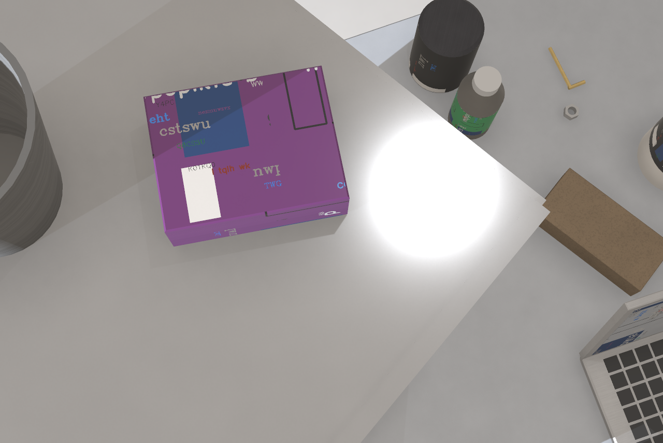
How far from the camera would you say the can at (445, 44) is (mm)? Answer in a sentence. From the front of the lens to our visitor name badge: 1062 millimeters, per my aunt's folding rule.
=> The range from the camera to the can at (445, 44) is 1003 millimeters.
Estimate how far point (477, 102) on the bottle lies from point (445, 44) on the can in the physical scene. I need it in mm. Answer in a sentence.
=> A string stretched from point (445, 44) on the can to point (477, 102) on the bottle would measure 73 millimeters.
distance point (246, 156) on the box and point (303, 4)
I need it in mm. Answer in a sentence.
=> As the crow flies, point (246, 156) on the box to point (303, 4) is 1705 millimeters.
